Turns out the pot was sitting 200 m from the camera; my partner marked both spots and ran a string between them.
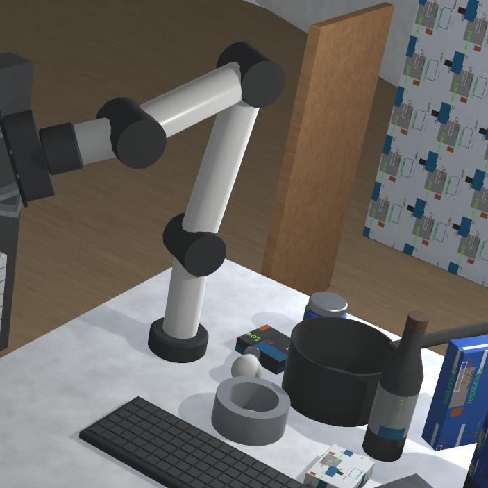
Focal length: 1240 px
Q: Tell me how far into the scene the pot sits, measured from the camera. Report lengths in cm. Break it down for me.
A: 200 m can't be right, so I'll go by the picture.
Actual span ≈ 14.5 cm
Endpoints: (288, 351), (377, 387)
Span in the image = sqrt((377 - 288)^2 + (387 - 351)^2) = 96 px
Distance from the camera = focal length * actual span / span in the image = 1240 * 14.5 / 96 = 187.3 cm
